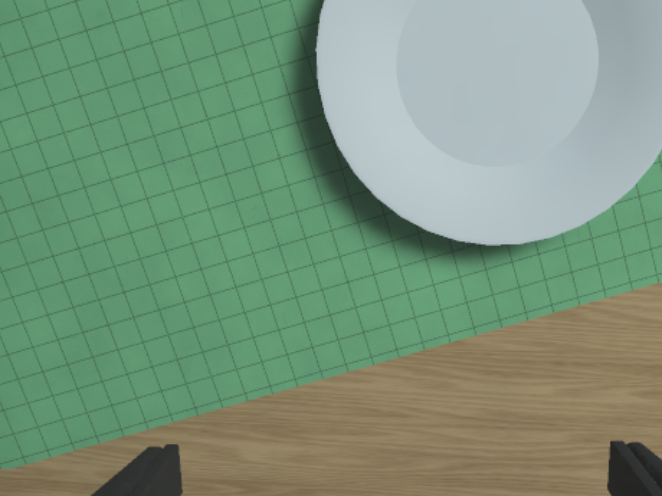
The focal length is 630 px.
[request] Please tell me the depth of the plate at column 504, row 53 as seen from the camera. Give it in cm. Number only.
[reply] 34
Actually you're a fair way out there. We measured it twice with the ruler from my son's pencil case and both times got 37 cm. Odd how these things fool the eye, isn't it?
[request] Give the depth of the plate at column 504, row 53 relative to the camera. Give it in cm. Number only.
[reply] 37
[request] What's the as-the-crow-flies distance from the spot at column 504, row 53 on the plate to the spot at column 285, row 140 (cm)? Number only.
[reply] 14
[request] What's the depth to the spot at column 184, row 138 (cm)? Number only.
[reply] 40
